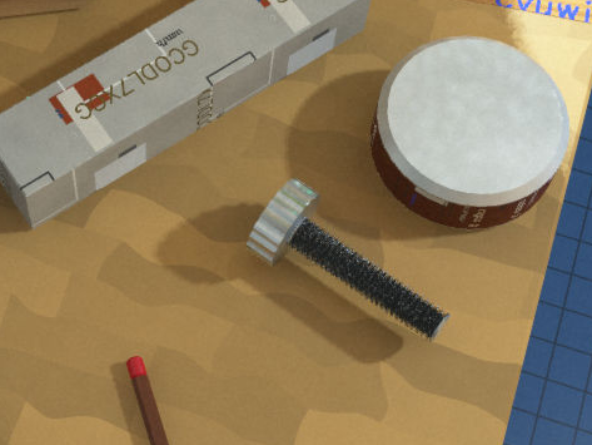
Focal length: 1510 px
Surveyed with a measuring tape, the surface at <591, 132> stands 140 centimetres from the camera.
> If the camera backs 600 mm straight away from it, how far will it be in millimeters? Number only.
2000
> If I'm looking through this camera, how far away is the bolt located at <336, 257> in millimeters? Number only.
578
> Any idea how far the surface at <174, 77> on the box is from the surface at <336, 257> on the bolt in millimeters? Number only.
94
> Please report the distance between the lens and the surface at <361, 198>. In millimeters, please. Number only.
612
